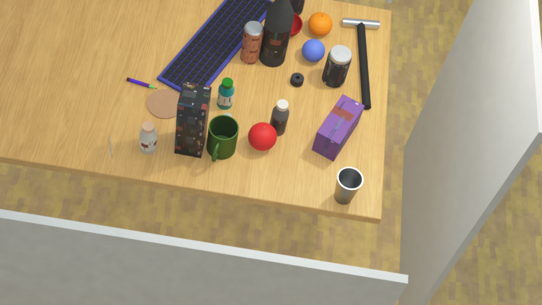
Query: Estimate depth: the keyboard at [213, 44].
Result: roughly 8 ft
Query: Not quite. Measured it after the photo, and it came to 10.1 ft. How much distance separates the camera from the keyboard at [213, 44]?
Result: 10.1 ft
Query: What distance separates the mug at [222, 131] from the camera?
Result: roughly 9.4 ft
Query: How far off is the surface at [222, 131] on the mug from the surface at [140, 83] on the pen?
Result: roughly 1.1 ft
